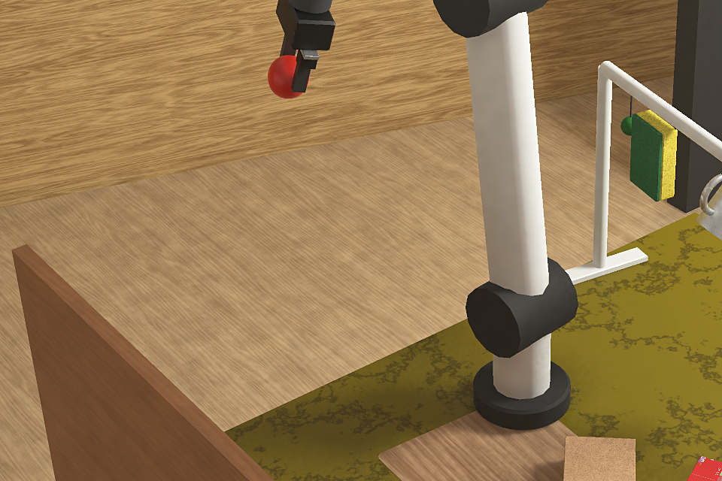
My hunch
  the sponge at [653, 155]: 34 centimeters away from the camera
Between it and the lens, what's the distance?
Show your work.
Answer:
Real span ≈ 11.9 cm
Endpoints: (651, 197), (655, 113)
Span in pixels = √((655 − 651)² + (197 − 113)²) = 84 px
Focal length ≈ 1720 px
Distance from the camera = focal length × real span / span in pixels = 1720 × 11.9 / 84 = 243.7 cm
